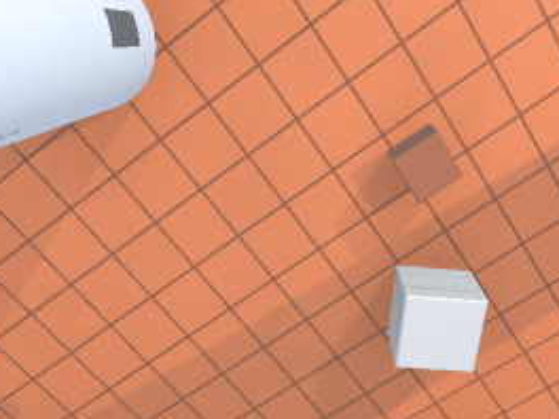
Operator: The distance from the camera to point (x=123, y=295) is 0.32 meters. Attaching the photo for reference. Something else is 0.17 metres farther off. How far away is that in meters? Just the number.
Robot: 0.49
